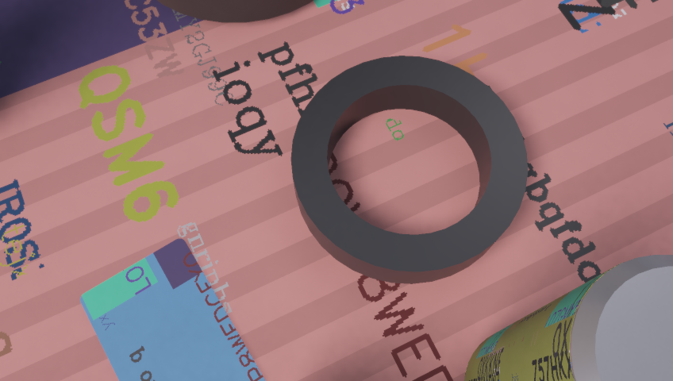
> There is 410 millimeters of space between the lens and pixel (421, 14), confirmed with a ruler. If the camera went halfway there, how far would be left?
205 millimeters
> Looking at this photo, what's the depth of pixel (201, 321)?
about 333 millimeters
